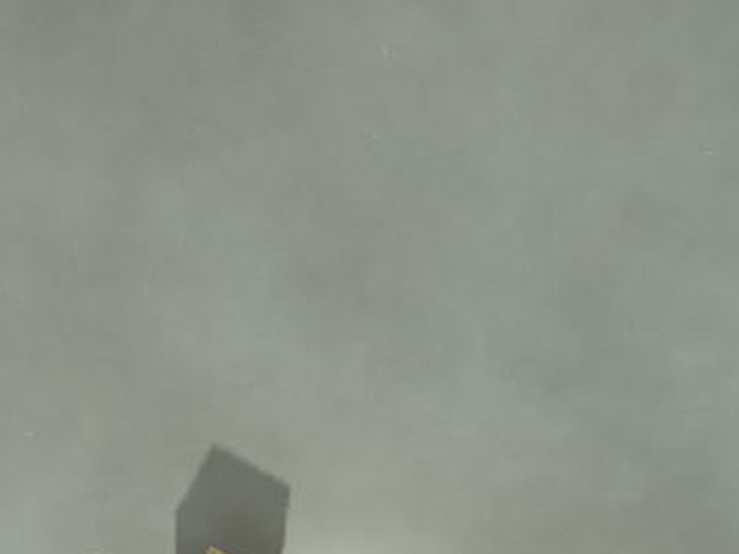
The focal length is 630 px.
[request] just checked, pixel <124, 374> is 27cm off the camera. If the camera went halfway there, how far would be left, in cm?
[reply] 13.5cm
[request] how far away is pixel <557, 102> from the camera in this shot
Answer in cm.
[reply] 24cm
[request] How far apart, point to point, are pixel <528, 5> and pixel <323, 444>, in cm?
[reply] 19.4cm
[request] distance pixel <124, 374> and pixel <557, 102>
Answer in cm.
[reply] 20.9cm
